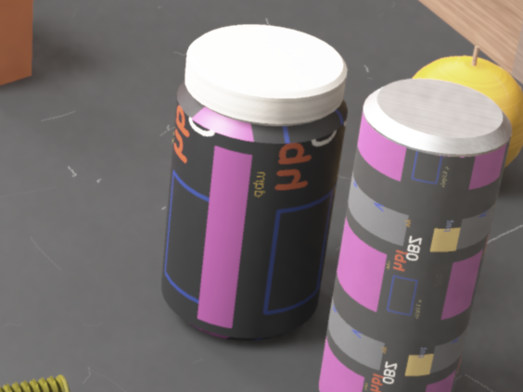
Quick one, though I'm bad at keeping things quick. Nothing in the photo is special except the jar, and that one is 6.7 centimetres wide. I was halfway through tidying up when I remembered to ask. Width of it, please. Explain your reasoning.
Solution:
True size = 6.7 cm (given)
So the width is 6.7 cm.
